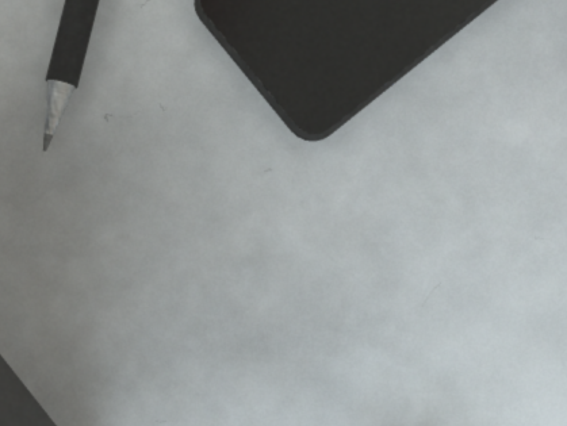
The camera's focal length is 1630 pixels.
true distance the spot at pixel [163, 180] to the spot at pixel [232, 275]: 4.3 cm
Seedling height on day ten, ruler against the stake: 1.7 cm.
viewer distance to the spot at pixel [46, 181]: 59.5 cm
